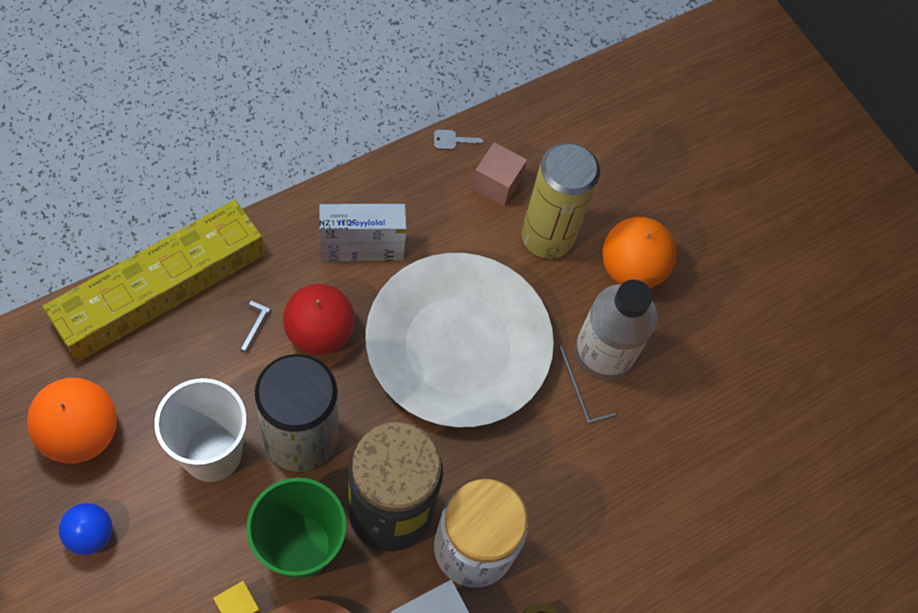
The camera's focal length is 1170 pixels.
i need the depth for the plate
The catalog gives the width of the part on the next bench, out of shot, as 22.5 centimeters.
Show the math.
Actual size: about 17.2 cm
Opposite edges: (366, 339), (552, 339)
Size in the image = 552 - 366 = 186 px
Depth = focal length * actual size / size in the image = 1170 * 17.2 / 186 = 108.2 cm
